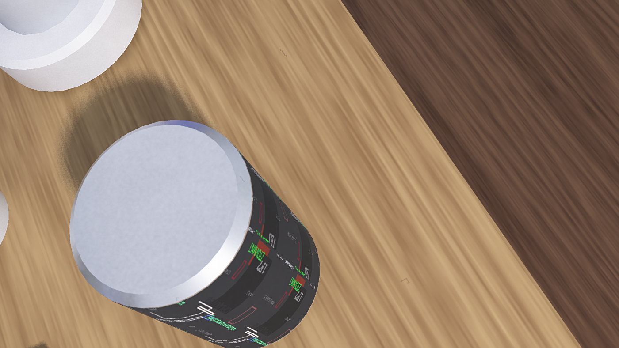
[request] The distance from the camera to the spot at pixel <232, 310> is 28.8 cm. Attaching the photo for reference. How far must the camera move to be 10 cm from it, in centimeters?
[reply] 18.8
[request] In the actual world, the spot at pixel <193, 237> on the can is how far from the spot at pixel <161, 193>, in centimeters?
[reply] 2.3
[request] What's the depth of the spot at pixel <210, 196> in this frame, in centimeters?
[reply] 26.6
